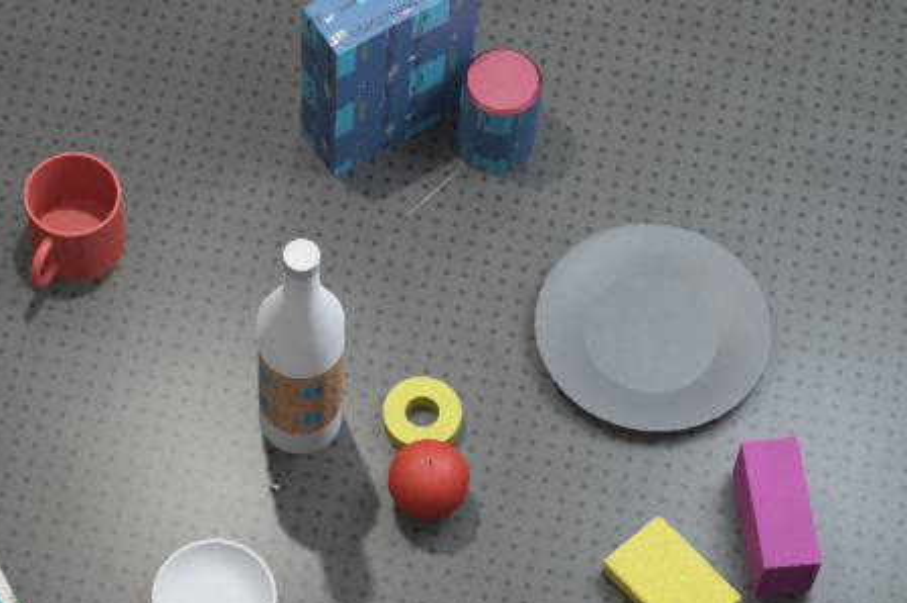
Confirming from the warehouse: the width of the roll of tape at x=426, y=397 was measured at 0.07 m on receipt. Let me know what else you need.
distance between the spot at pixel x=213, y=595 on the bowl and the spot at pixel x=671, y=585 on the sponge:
0.39 m
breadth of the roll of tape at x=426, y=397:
0.07 m
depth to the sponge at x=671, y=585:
2.6 m
